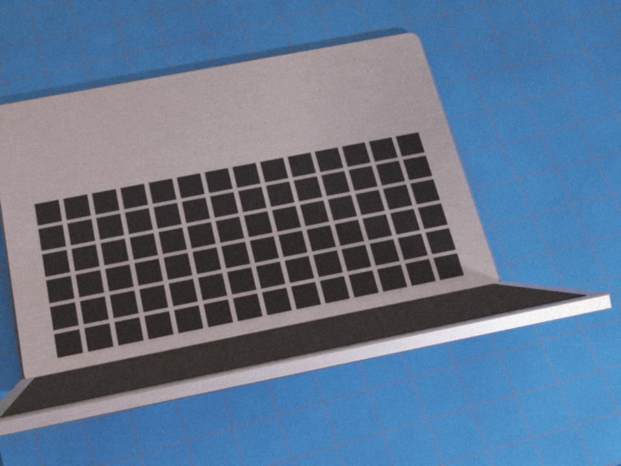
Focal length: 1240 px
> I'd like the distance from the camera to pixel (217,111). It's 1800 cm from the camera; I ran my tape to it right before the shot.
1800 cm can't be right. It looks like about 85.8 cm.
